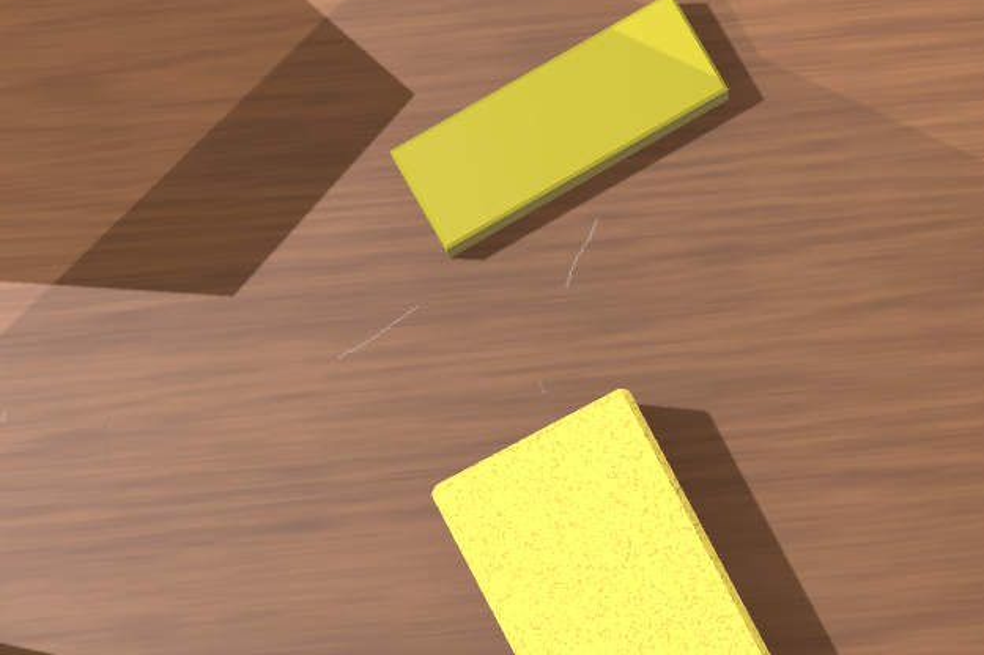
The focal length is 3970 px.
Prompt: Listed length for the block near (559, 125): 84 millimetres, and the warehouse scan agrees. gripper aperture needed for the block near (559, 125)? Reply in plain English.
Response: The physical width of the block near (559, 125) comes out to 32 millimetres.

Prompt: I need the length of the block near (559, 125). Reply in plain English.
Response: The true length of the block near (559, 125), not its pixel size, is 84 millimetres.

